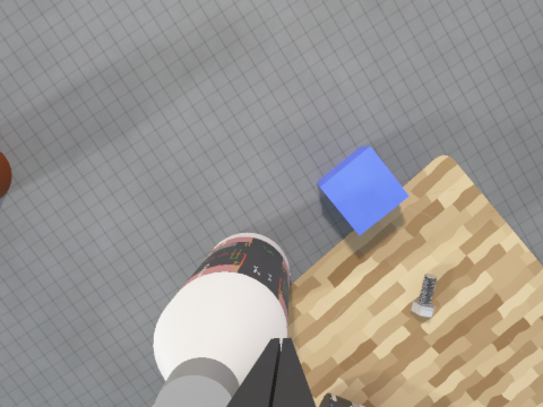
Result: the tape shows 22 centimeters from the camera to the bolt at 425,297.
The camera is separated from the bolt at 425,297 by 22 centimeters.
